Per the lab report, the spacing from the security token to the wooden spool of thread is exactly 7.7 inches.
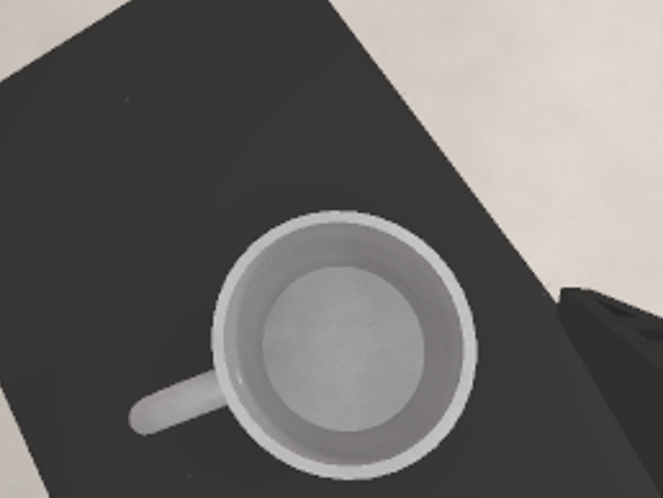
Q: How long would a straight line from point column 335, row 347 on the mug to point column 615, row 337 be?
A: About 6.7 inches.
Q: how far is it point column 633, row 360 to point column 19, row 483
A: About 9.7 inches.
